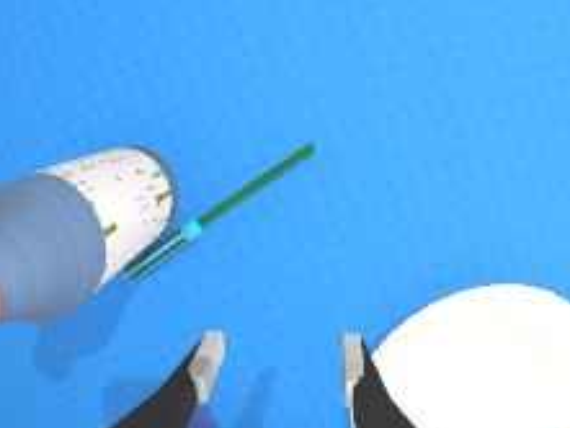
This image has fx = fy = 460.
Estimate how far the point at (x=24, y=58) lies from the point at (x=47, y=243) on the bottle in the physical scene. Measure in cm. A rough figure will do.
19 centimeters
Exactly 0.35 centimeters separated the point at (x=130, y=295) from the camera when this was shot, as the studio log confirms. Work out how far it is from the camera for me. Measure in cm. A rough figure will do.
That 0.35 centimeters doesn't fit this picture. I'd estimate 30 centimeters.
